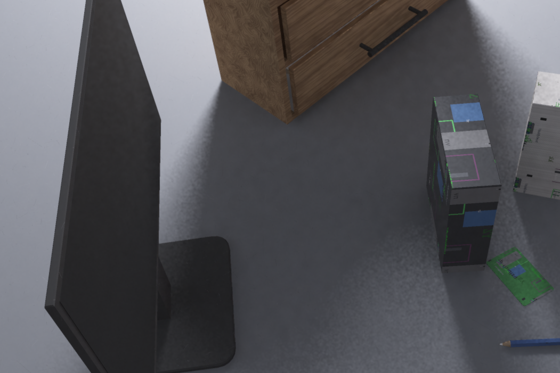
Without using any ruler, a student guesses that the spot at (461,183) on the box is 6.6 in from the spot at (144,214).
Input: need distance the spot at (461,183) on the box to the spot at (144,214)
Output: Around 15.9 in.
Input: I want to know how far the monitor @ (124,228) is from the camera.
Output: Around 32 in.
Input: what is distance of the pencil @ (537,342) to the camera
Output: Around 38 in.
